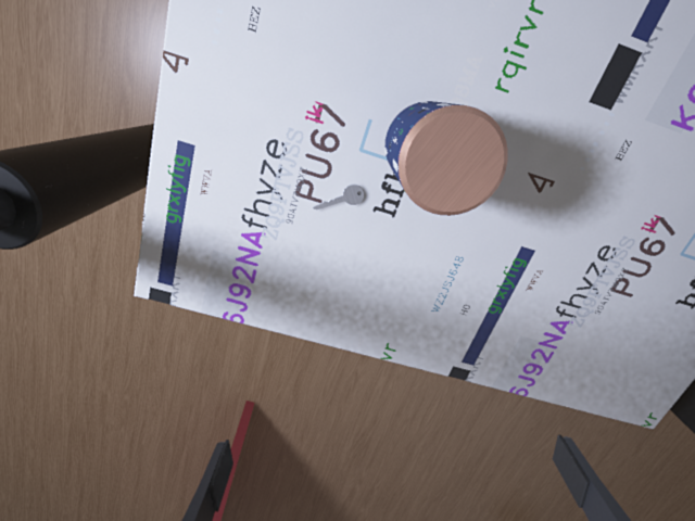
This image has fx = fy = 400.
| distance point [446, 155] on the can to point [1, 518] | 2559mm |
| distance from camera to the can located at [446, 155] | 264mm |
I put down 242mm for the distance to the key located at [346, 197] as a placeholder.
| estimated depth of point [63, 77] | 1092mm |
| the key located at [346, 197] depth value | 383mm |
